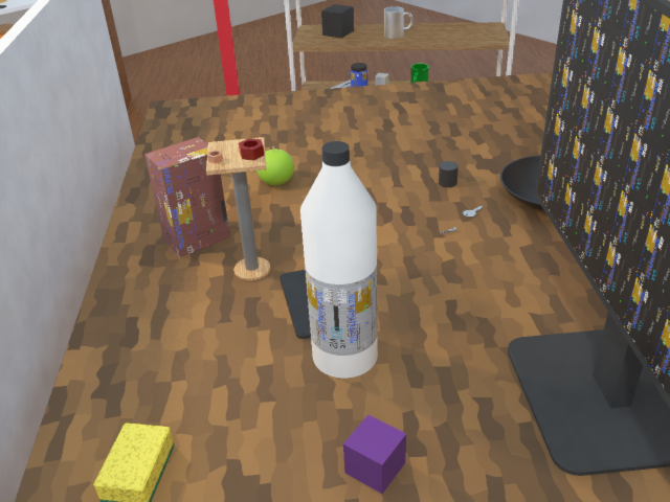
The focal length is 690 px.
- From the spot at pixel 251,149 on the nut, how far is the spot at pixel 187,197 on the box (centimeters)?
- 19.3 centimeters
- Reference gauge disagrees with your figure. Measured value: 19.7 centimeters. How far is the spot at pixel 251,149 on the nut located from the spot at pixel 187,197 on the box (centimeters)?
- 19.7 centimeters
